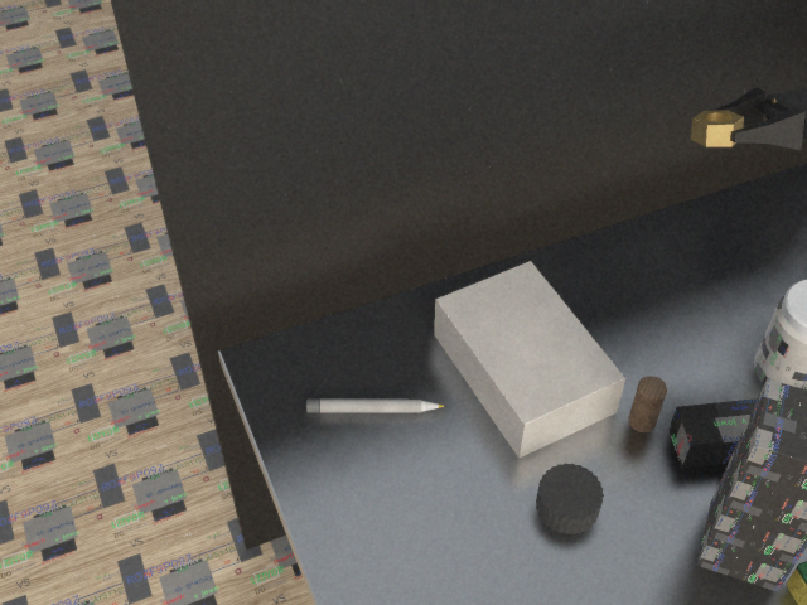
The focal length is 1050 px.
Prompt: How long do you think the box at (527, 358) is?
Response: Approximately 182 millimetres.

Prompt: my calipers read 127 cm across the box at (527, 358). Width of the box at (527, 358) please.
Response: About 127 millimetres, going by the photo. Is 127 cm a typo?

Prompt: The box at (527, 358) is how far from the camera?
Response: Approximately 1034 millimetres.

